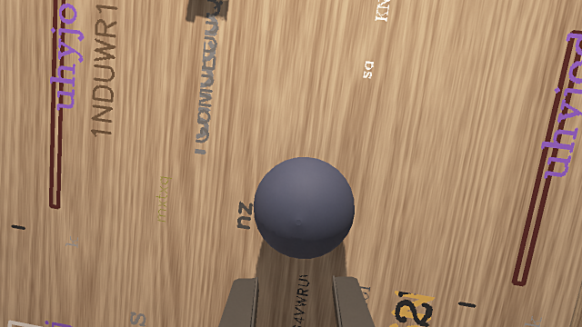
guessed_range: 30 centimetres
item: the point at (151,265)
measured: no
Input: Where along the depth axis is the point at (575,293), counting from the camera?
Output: Seen from the camera, the point at (575,293) lies at a depth of 29.5 centimetres.
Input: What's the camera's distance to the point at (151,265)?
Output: The z-distance from the camera to the point at (151,265) is 33.3 centimetres.
